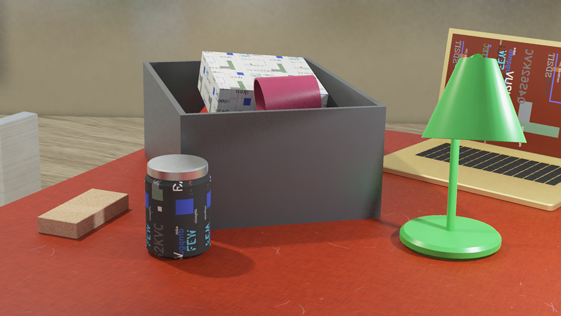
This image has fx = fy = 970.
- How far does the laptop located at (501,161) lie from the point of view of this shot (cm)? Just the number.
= 171.4
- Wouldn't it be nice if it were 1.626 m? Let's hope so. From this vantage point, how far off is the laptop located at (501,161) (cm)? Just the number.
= 171.4
